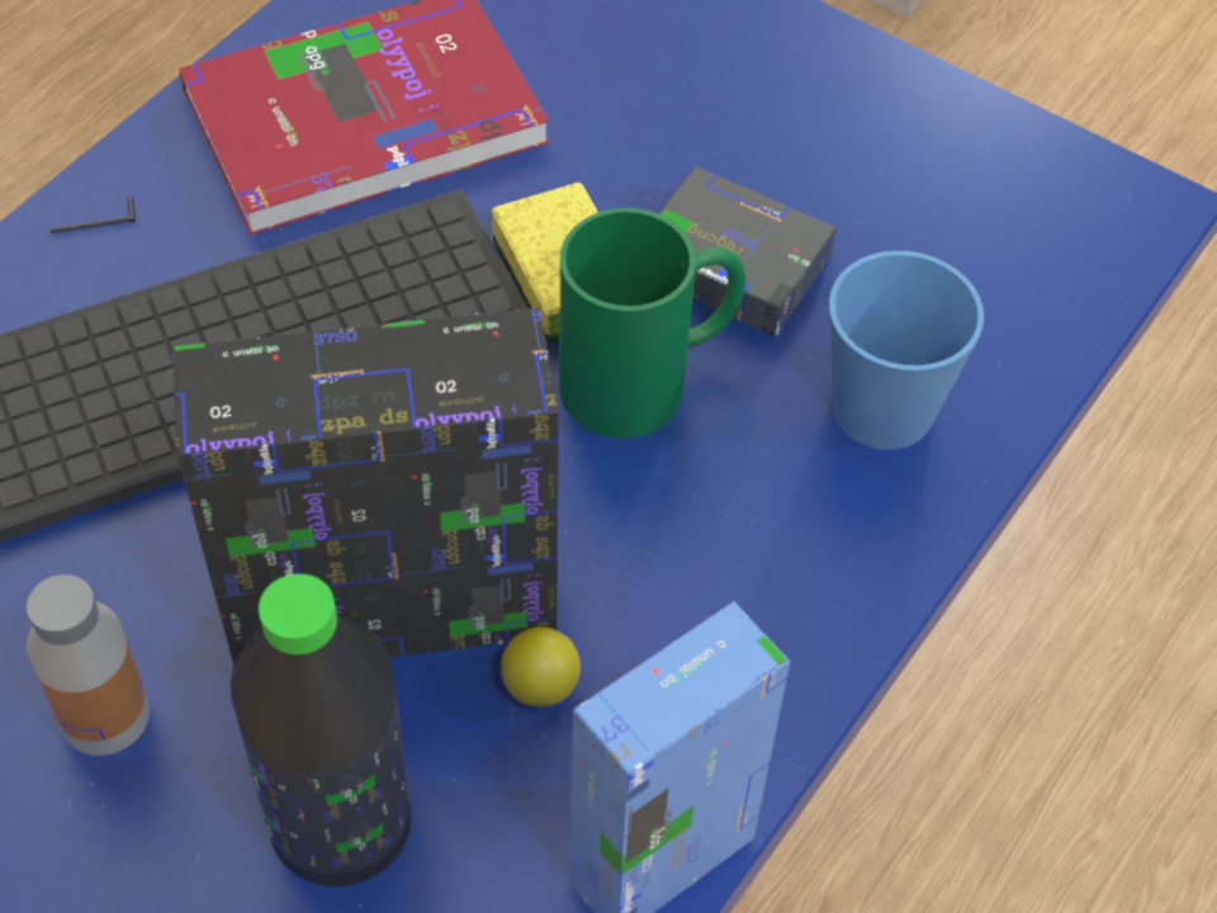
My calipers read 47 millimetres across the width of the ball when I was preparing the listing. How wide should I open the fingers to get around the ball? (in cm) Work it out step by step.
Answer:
True span = 4.7 cm, as given
So the width is 4.7 cm.
